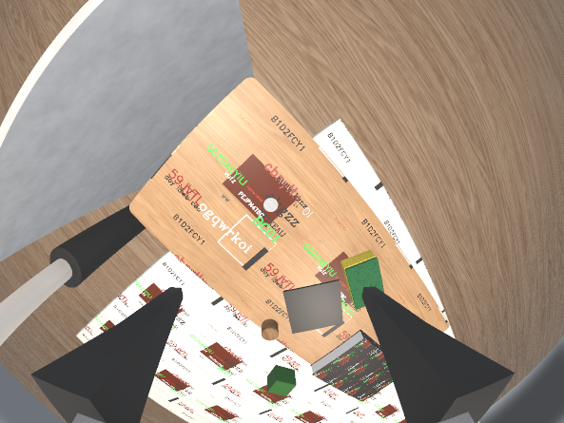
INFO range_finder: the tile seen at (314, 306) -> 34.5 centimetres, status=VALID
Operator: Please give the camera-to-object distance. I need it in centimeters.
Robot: 34.5 centimetres.
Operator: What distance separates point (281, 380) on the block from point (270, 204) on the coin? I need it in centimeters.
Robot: About 27.4 centimetres.
